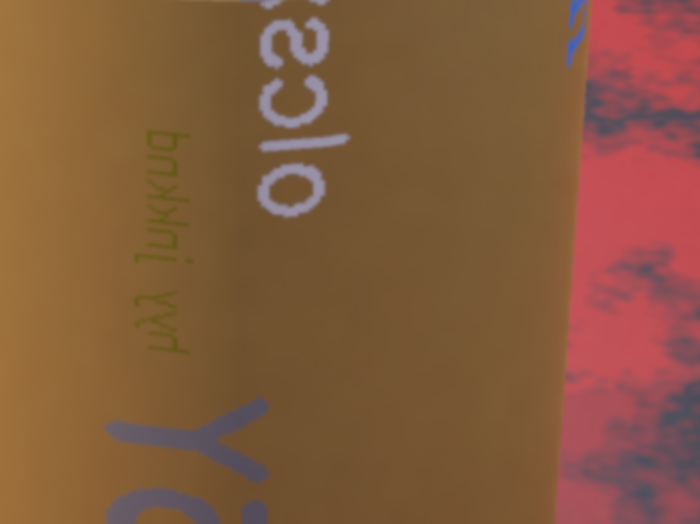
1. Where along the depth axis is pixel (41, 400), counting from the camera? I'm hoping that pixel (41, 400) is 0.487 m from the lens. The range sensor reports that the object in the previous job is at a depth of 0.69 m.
0.354 m
